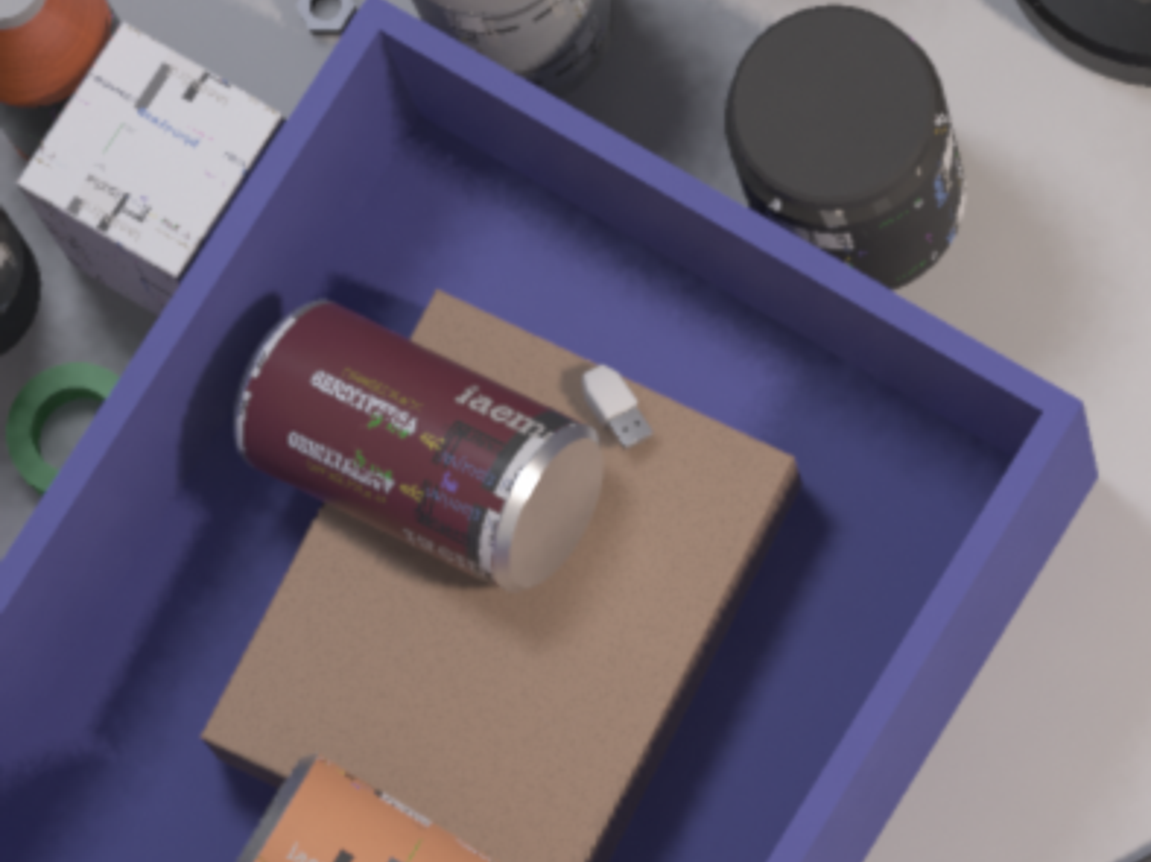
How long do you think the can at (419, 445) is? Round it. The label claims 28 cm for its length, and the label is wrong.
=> 13 cm
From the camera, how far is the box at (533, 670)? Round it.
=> 292 cm
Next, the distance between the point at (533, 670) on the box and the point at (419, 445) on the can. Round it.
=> 10 cm
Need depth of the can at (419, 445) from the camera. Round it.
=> 288 cm
